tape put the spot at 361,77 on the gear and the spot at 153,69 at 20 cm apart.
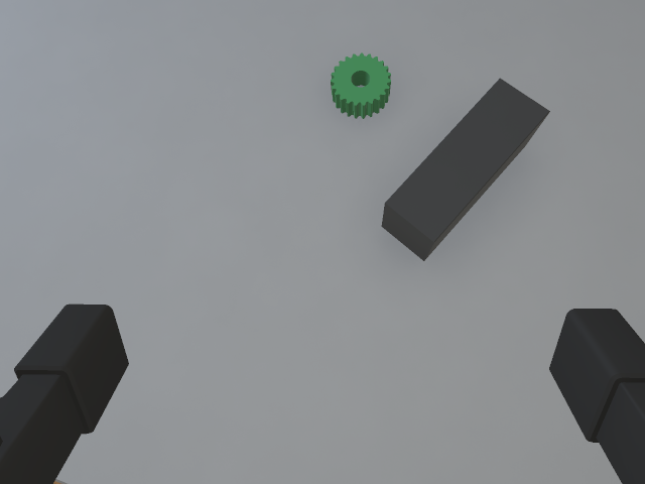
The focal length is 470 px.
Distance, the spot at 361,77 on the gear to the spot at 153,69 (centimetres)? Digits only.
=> 20
